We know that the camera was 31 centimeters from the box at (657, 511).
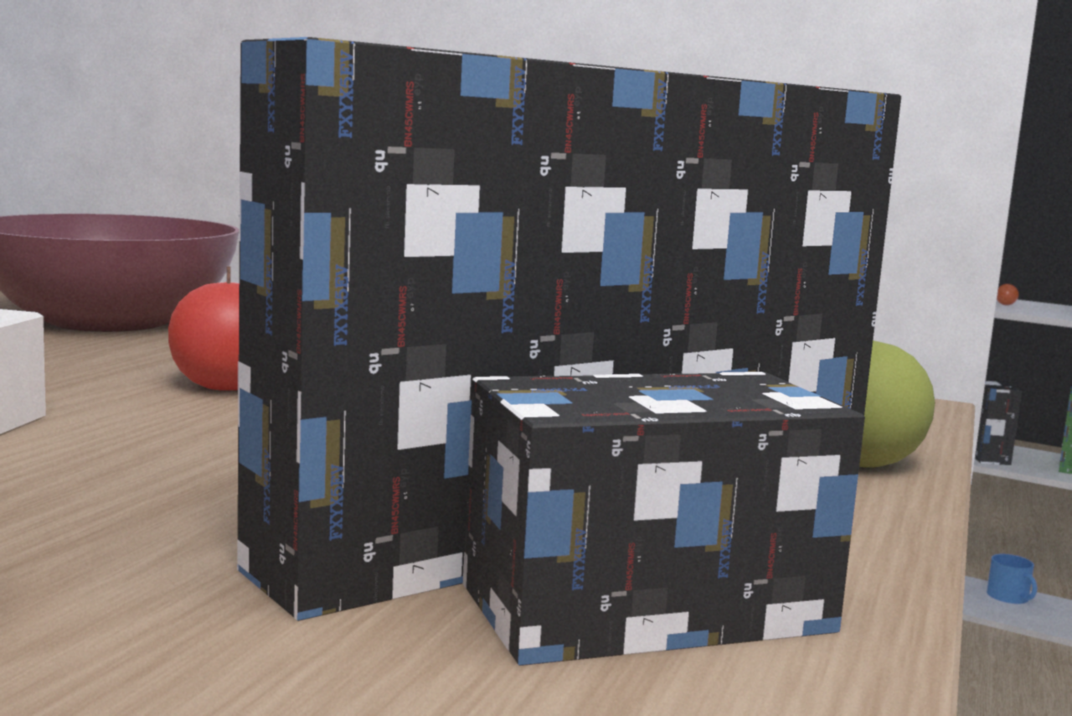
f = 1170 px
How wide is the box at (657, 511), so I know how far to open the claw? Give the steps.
Depth ≈ 31.0 cm (as stated)
Edge pixels: (465, 521), (852, 514)
Span in the image = √((852 − 465)² + (521 − 514)²) = 387 px
Physical span = depth × span in the image / focal length = 31.0 × 387 / 1170 = 10.3 cm
